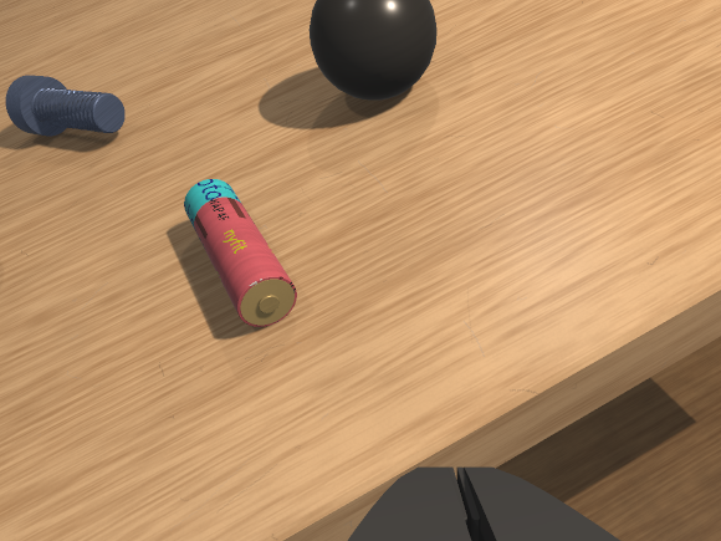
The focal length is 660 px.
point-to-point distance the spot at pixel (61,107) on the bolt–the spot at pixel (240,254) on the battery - 17.9 centimeters
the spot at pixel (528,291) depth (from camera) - 21.1 centimeters
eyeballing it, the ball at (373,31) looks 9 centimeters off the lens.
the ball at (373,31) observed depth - 27.3 centimeters
